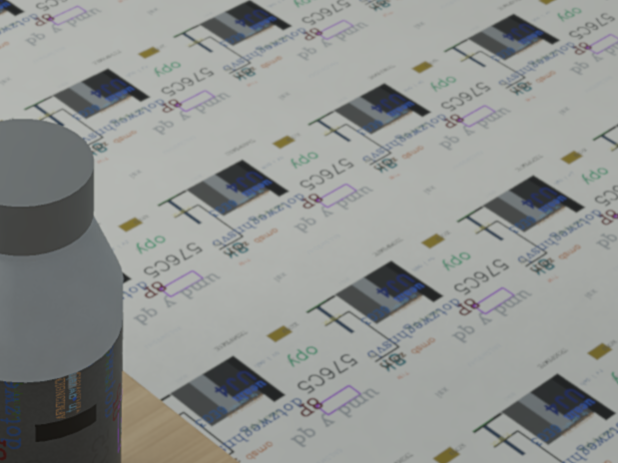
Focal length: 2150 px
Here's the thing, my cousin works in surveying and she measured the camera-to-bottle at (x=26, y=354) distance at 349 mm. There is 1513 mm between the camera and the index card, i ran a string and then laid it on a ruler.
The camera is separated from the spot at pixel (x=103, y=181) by 1242 mm.
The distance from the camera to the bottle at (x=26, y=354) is 349 mm.
